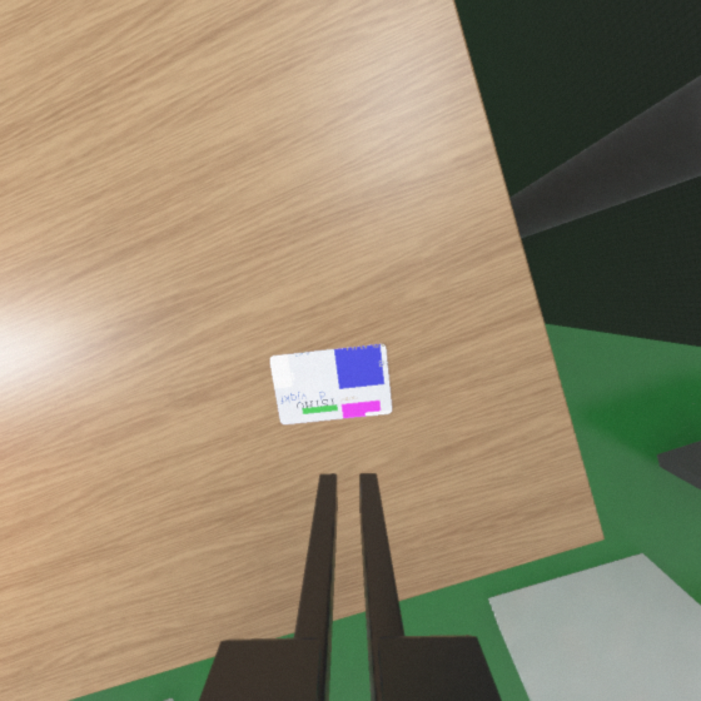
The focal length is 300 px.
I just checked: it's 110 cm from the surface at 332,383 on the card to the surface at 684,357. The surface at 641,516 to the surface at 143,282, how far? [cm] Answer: 132.2 cm.
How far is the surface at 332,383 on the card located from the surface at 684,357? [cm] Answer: 110 cm.
